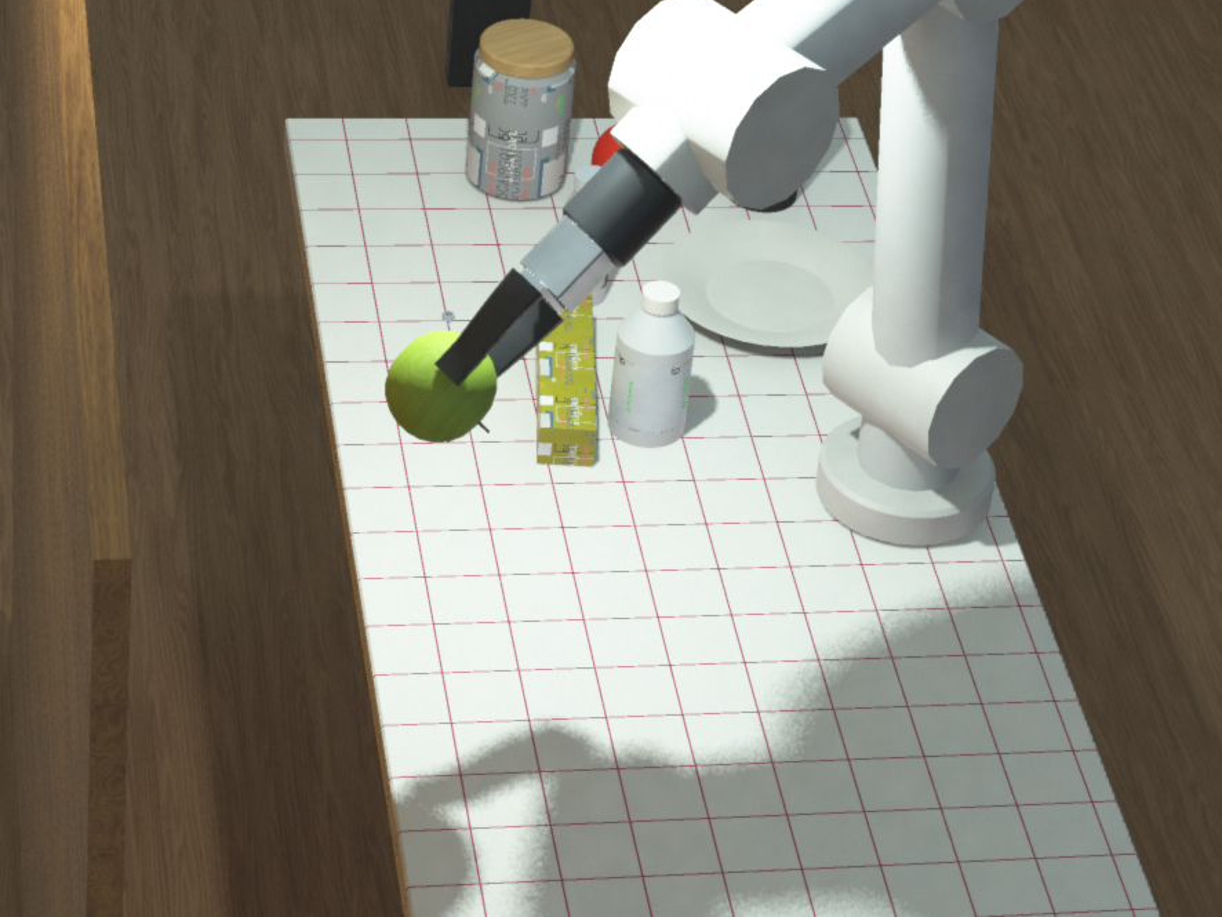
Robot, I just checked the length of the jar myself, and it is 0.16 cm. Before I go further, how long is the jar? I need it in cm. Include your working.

0.16 cm can't be right, so I'll go by the picture.
Depth ≈ 344.4 cm
Edges: (511, 200), (529, 19)
Span in the image = √((529 - 511)² + (200 - 19)²) = 182 px
Focal length ≈ 3940 px
True span = depth × span in the image / focal length = 344.4 × 182 / 3940 = 15.9 cm
